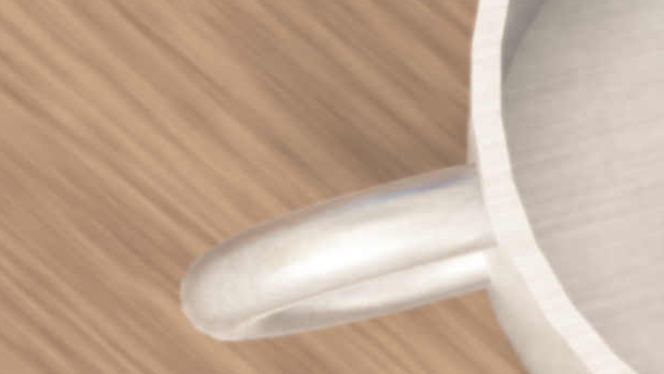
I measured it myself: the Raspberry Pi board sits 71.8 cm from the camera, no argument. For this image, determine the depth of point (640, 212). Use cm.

~35 cm

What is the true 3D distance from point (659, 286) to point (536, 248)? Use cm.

~7.9 cm

